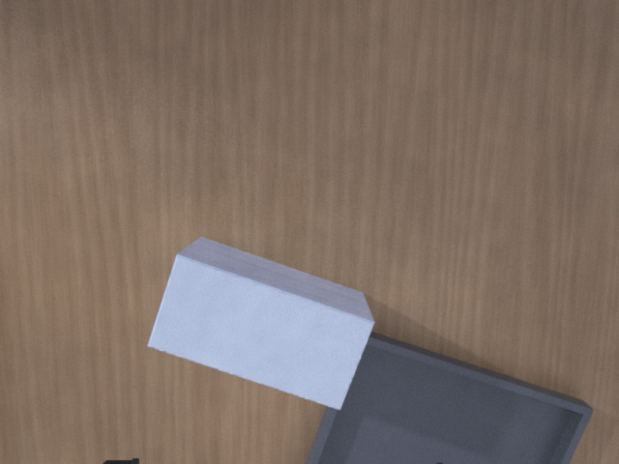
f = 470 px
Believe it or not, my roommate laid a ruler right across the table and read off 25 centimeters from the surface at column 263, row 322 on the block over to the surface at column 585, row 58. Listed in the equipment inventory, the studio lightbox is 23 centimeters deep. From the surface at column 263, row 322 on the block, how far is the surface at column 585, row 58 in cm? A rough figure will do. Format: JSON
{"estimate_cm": 25}
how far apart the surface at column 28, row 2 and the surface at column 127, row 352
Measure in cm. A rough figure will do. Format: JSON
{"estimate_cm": 23}
